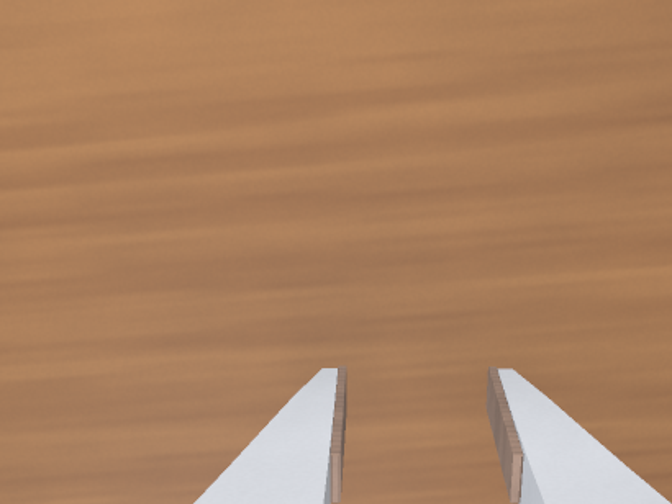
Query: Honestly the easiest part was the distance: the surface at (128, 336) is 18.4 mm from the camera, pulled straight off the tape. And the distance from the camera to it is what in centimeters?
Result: That 18.4 mm doesn't fit this picture. I'd estimate 18.4cm.
